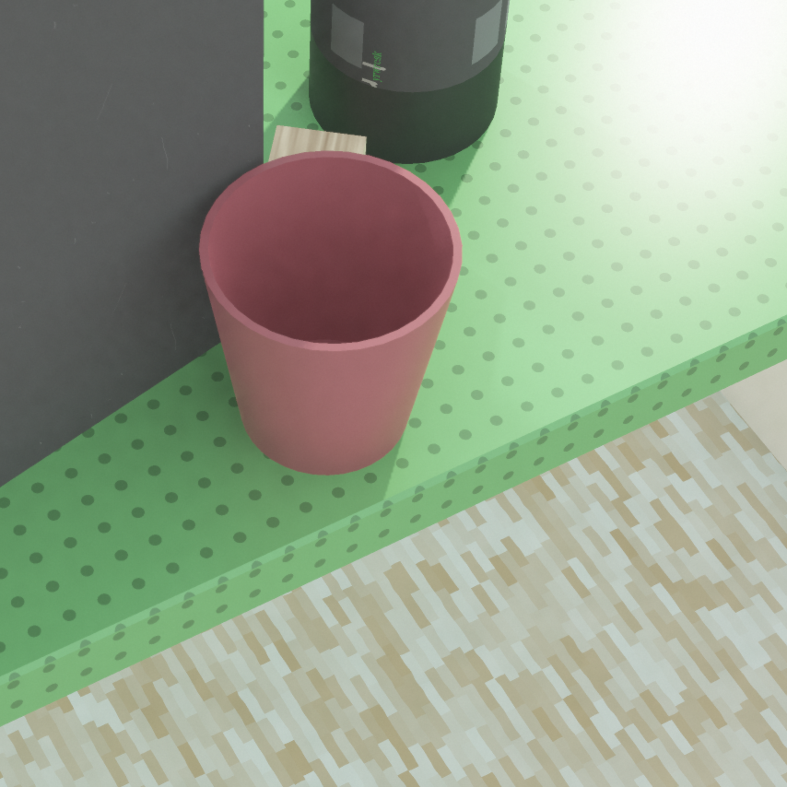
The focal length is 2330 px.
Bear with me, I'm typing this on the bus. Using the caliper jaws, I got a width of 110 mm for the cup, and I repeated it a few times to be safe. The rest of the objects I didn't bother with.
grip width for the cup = 110 mm
